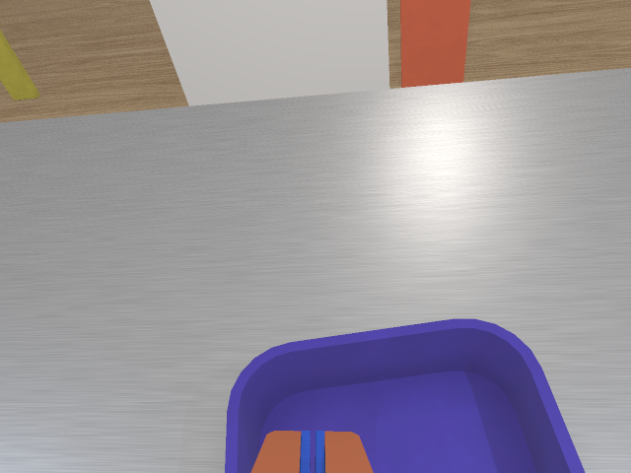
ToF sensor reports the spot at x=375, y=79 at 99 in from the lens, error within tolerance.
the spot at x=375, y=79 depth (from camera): 99 in
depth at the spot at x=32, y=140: 33 in
